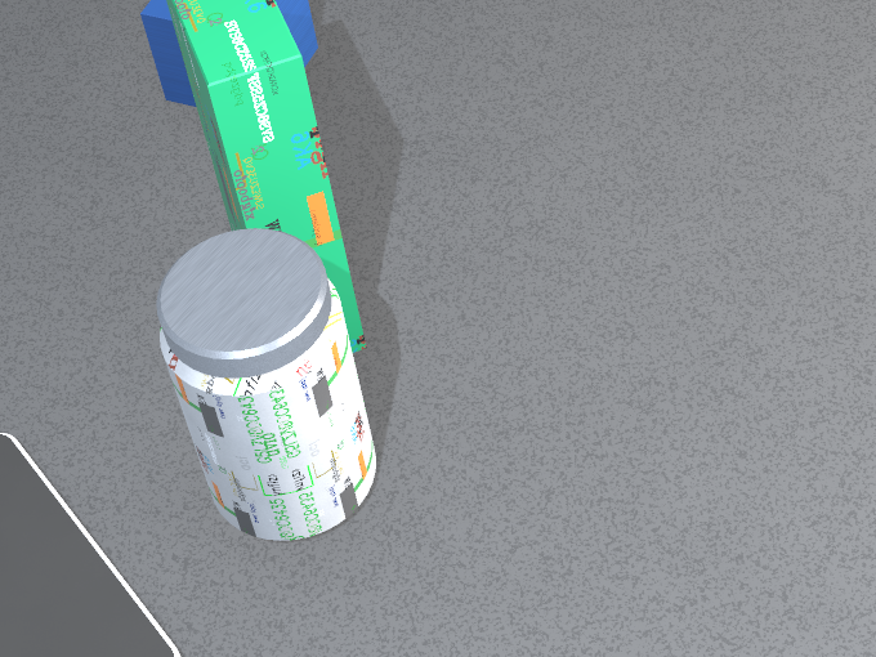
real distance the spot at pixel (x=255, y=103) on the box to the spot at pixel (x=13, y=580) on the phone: 22 cm.
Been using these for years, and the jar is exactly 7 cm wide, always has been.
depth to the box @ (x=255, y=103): 75 cm.
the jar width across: 7 cm.
